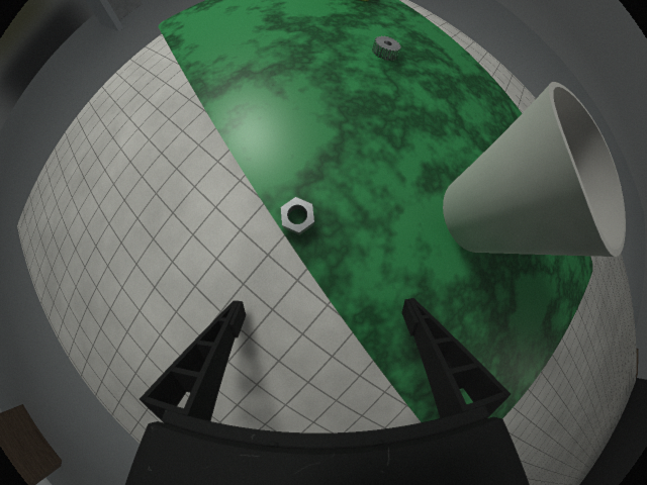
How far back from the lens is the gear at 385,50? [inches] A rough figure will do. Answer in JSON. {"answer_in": 7}
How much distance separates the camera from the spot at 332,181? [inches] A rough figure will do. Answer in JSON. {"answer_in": 6}
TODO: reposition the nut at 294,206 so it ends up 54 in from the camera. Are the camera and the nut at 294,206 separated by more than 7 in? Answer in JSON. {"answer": false}
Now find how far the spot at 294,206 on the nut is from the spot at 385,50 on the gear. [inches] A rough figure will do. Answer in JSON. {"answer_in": 7}
